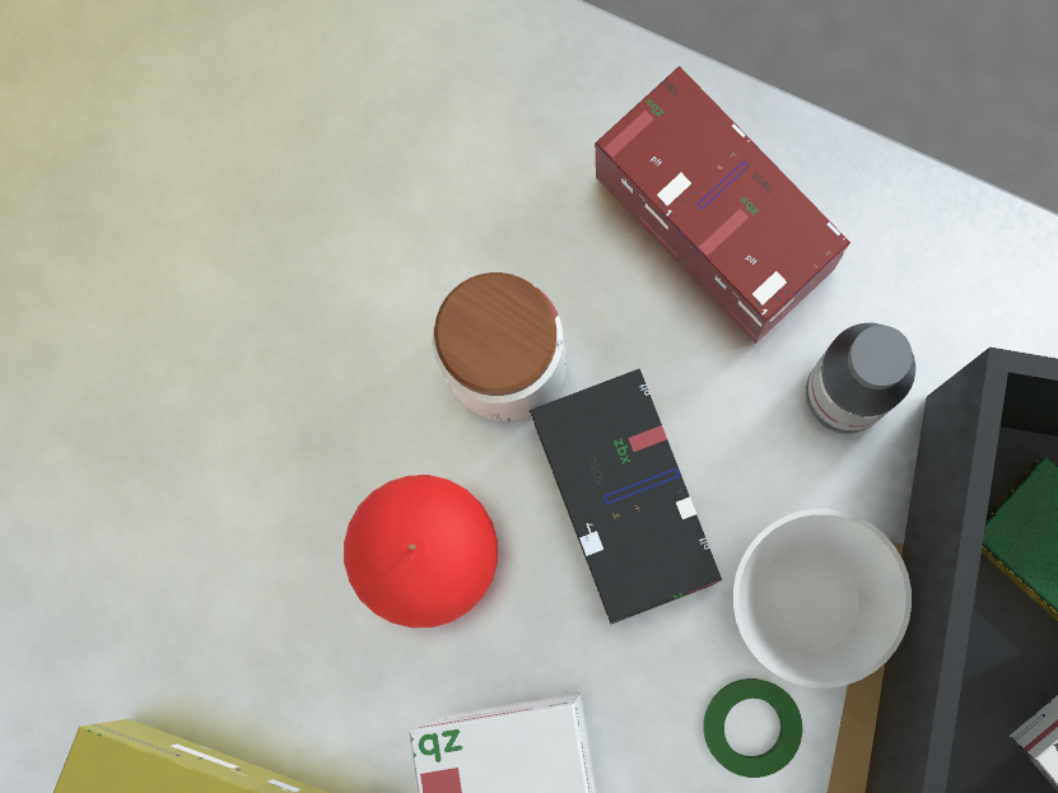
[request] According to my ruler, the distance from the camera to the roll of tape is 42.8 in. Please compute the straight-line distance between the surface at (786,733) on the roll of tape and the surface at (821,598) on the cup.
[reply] 3.4 in.
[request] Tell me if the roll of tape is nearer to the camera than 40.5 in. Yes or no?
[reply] No.
